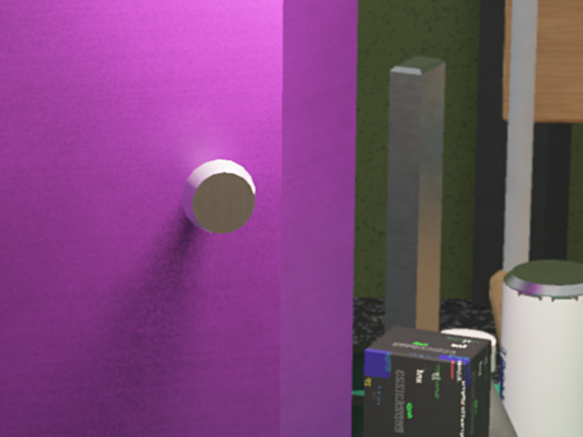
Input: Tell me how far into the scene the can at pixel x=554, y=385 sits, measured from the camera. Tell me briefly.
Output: 1395 mm.
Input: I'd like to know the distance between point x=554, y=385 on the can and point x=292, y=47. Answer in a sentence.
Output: They're about 236 mm apart.
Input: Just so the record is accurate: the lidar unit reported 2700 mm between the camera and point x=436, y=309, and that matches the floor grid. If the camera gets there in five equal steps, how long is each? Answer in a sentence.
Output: That would be 540 mm.
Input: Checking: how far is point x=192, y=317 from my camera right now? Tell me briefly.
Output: 1053 mm.
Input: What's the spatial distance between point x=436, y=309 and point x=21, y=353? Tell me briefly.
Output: Straight line: 1680 mm.
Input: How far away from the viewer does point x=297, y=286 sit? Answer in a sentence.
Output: The camera is 1364 mm from point x=297, y=286.
